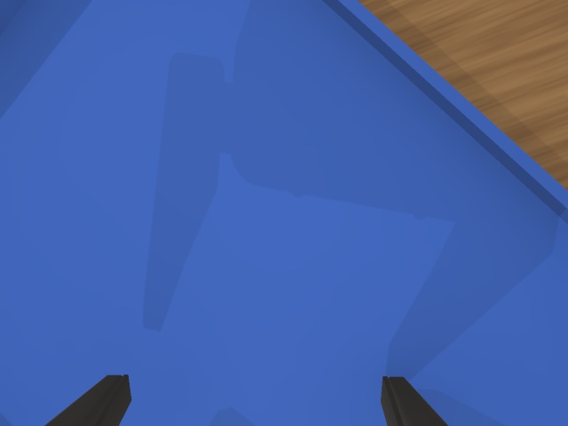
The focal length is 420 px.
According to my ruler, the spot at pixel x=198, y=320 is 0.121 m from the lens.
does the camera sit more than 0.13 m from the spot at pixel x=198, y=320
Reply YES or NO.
NO.
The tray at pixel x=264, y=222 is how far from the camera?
Roughly 0.116 m.
